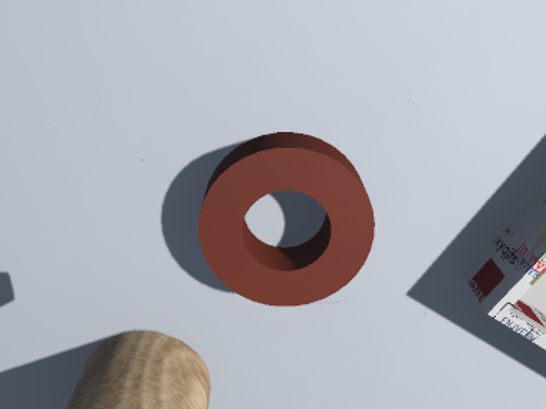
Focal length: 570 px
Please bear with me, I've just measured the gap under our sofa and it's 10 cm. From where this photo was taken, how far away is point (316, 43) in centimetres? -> 19.6 cm
